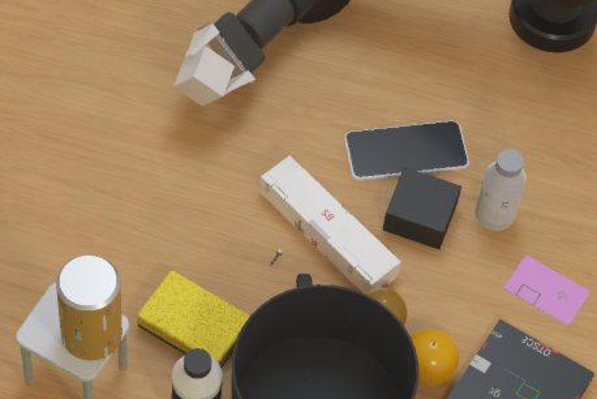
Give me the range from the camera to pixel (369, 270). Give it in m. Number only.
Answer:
2.21
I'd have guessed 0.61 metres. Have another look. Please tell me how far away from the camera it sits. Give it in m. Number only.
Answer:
2.21
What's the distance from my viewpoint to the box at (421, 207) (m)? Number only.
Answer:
2.25
